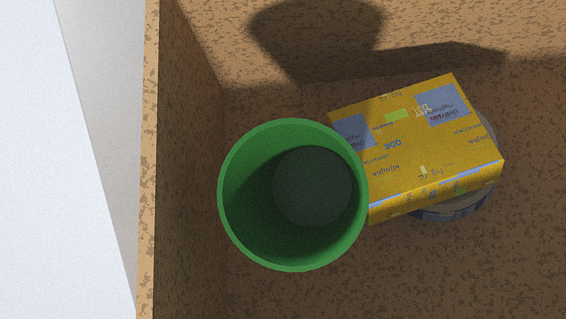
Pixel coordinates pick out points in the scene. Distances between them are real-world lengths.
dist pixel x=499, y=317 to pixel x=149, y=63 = 0.281 metres
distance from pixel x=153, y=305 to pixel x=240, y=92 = 0.251 metres
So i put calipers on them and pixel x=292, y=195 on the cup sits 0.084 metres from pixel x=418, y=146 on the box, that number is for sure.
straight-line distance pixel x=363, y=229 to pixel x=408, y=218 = 0.033 metres
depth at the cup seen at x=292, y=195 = 0.447 metres
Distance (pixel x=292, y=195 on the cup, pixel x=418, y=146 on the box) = 0.084 metres
